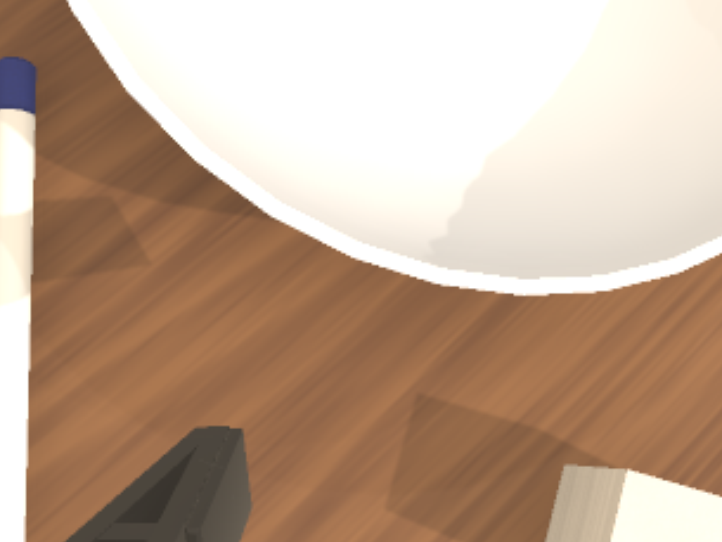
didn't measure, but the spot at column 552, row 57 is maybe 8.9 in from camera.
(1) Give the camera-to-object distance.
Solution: About 9 in from the camera.
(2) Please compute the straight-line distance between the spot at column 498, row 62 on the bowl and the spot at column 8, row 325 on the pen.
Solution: Close to 5 in.
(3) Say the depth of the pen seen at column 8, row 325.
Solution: The depth is 7.8 in.
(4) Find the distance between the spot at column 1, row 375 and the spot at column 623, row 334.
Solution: Roughly 5.6 in in a straight line.
